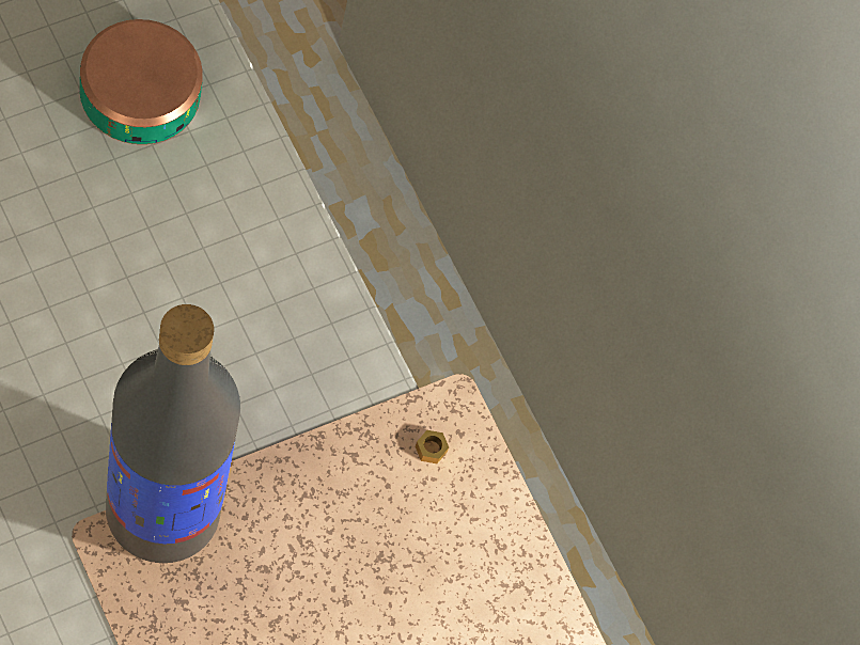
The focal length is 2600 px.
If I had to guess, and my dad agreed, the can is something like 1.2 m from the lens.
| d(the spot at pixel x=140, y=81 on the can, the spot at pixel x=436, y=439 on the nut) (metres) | 0.3 |
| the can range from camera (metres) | 1.8 |
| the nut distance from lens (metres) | 1.8 |
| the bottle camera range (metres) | 1.5 |
